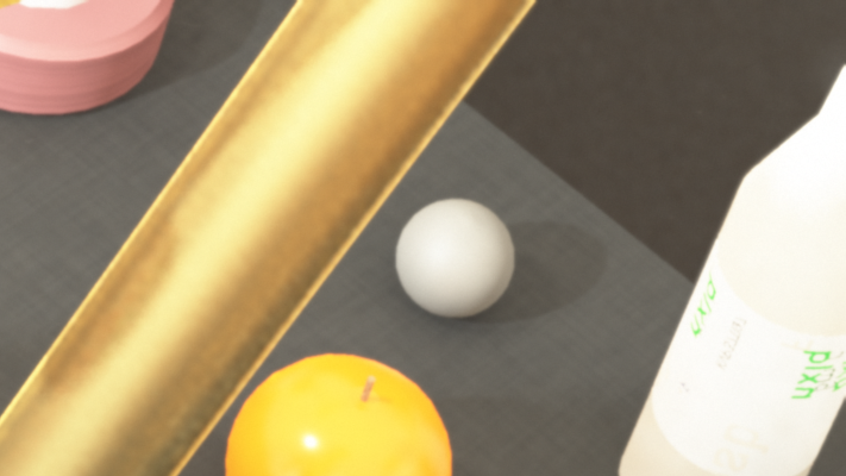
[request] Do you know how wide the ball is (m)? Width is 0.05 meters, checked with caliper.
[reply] 0.05 meters
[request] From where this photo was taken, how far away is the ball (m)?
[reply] 2.44 meters
